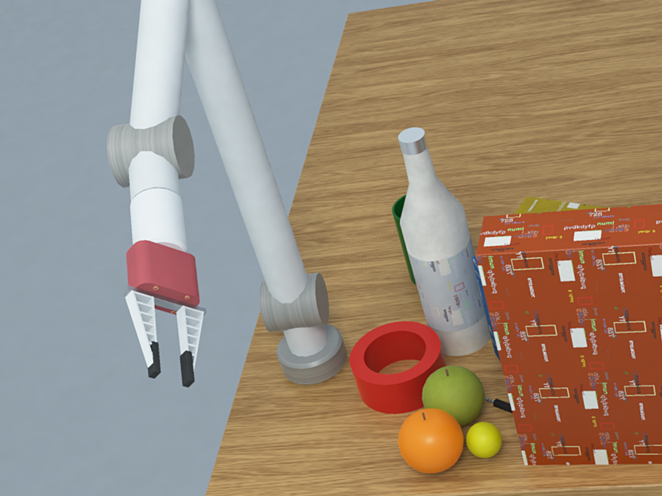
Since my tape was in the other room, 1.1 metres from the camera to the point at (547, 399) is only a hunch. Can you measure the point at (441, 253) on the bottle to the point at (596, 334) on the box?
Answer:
0.27 metres
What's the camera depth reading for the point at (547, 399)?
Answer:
1.44 metres
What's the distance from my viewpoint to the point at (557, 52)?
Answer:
2.18 metres
